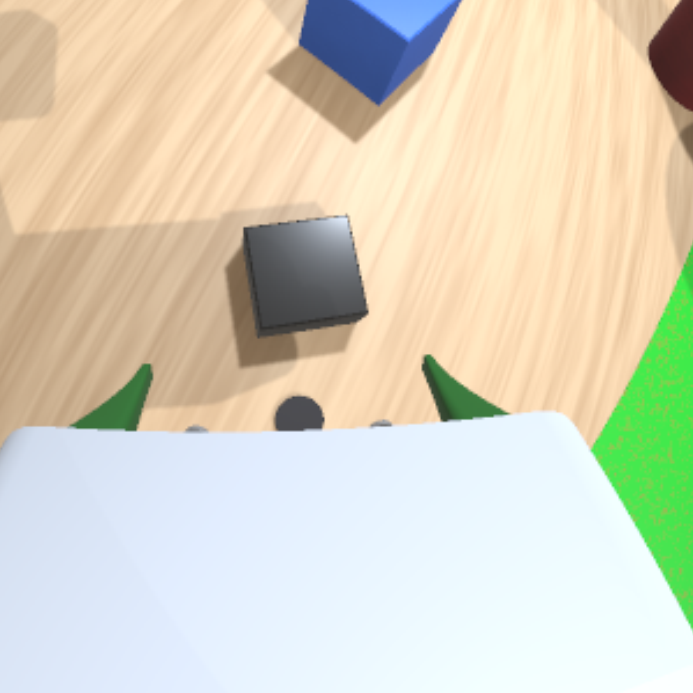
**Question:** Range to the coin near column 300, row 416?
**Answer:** around 20.5 cm

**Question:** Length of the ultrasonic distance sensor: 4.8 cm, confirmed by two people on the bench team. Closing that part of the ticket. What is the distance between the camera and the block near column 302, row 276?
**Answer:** around 19.3 cm

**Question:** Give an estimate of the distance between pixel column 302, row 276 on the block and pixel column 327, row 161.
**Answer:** around 6.2 cm

